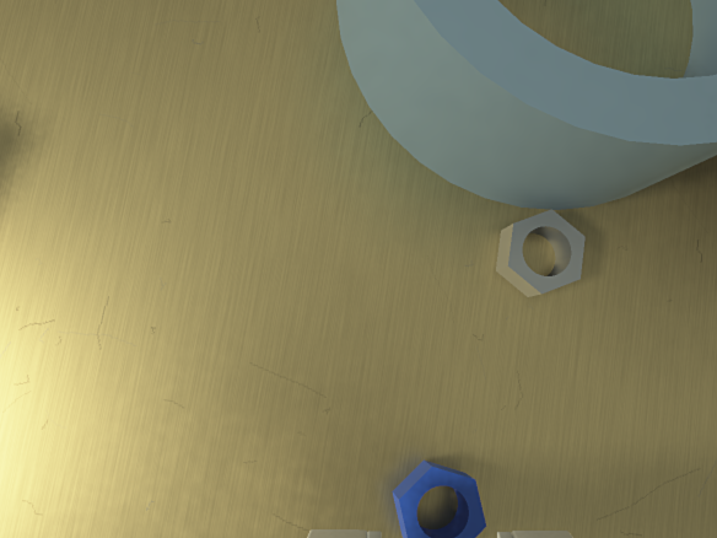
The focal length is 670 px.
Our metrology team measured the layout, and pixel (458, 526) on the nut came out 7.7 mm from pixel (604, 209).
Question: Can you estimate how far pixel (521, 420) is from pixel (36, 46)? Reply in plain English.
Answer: The distance is about 13.3 cm.

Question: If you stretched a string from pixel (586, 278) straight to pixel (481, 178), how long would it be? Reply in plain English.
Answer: I'd say 3.5 cm.

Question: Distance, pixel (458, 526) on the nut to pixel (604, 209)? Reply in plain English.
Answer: That 7.7 mm doesn't fit this picture. I'd estimate 7.7 cm.

